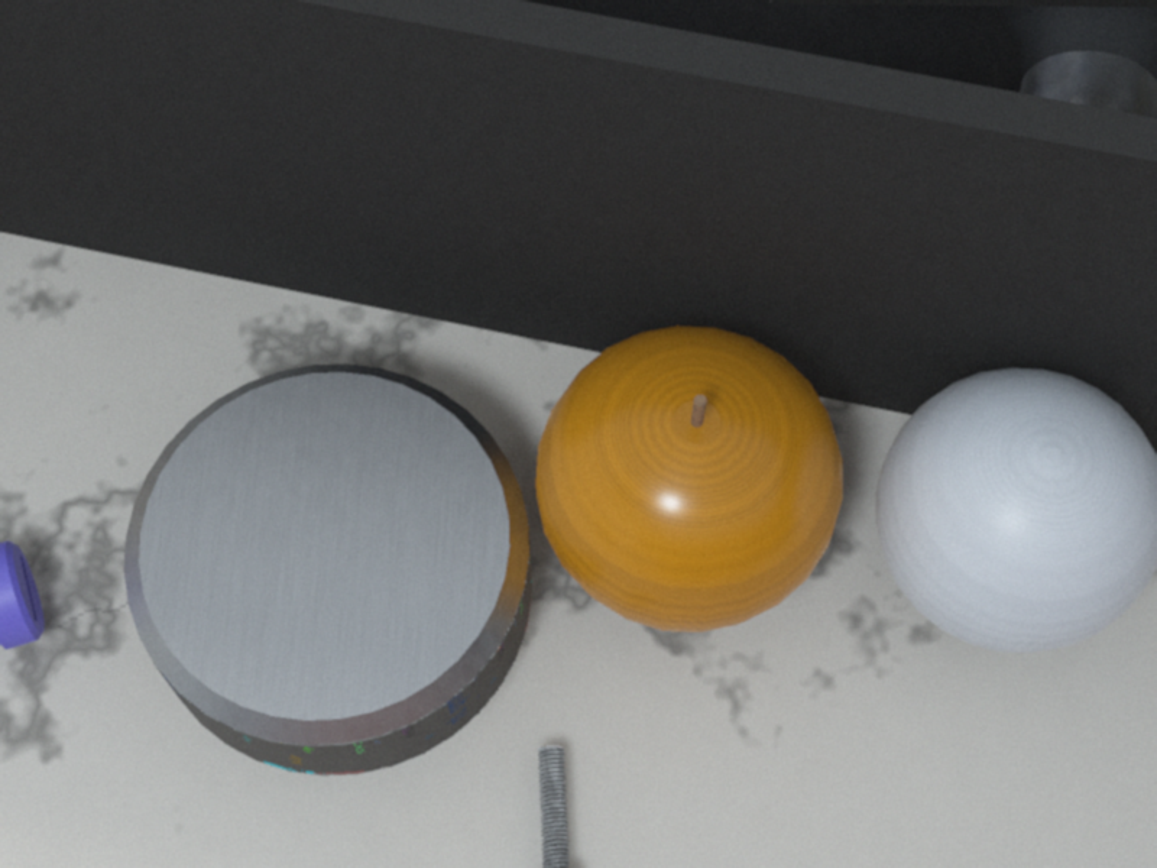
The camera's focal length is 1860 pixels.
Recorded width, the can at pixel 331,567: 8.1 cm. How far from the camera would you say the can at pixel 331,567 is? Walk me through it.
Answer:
Physical size = 8.1 cm (your figure)
Edges: (125, 569), (530, 569)
Size in pixels = 530 - 125 = 405 px
Distance from the camera = focal length * physical size / size in pixels = 1860 * 8.1 / 405 = 37.2 cm
